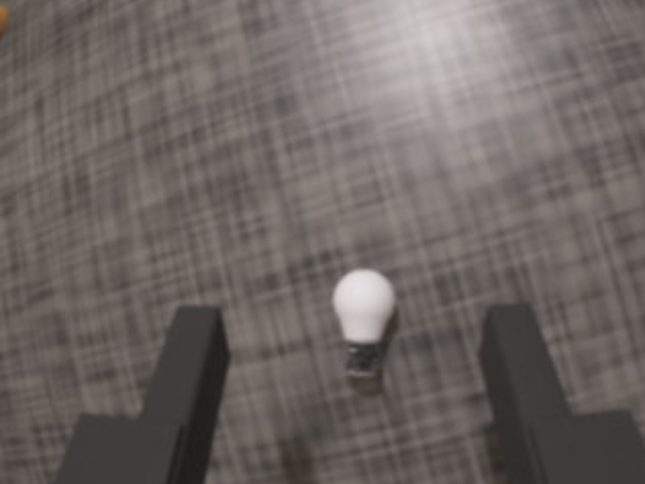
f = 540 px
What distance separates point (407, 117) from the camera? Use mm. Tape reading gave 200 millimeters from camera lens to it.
200 millimetres.

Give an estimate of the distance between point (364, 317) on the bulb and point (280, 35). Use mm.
123 millimetres.

